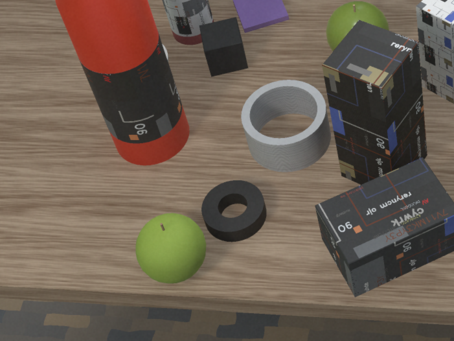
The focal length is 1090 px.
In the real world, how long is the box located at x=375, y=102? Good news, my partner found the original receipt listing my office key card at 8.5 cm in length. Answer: 16.6 cm
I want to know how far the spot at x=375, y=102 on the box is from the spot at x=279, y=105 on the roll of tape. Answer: 22.3 cm
